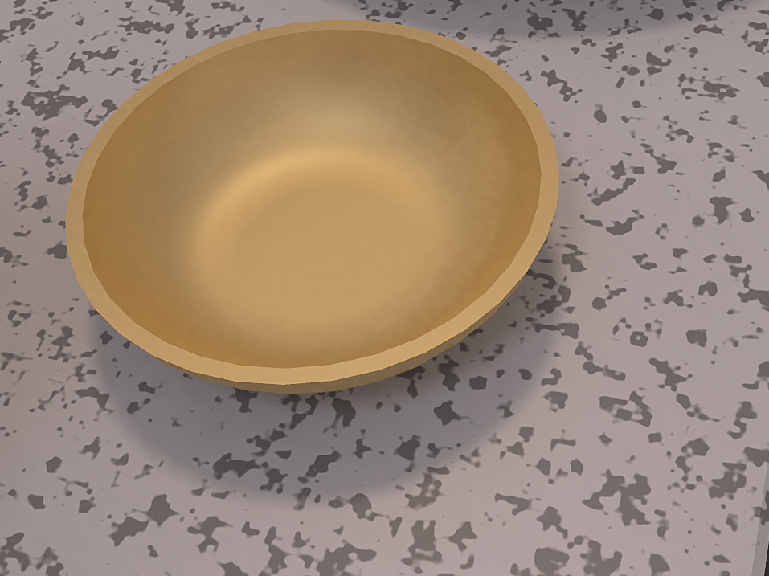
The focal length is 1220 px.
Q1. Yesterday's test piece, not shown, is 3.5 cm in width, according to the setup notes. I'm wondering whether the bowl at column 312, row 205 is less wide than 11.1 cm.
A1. yes

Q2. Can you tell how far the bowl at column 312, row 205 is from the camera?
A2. 23.2 cm

